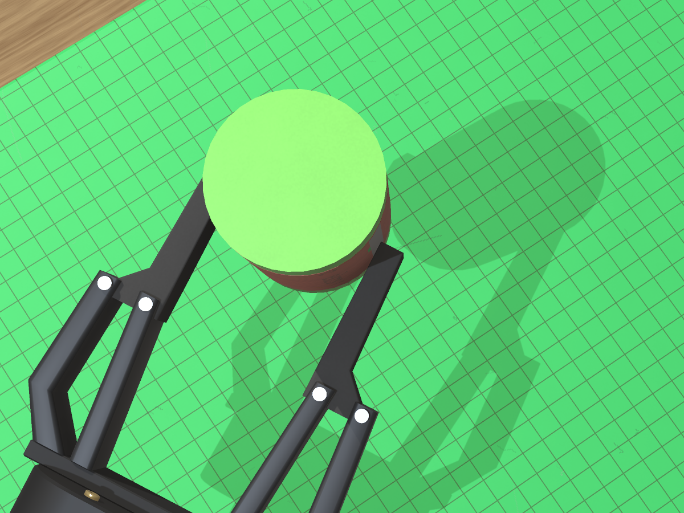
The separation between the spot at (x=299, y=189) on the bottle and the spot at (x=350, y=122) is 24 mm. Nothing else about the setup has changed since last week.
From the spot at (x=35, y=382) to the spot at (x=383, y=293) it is 114 mm.
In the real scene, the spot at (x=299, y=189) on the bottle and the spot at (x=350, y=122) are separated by 24 mm, point to point.
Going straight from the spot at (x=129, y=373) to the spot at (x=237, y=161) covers 92 mm.
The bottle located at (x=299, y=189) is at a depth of 444 mm.
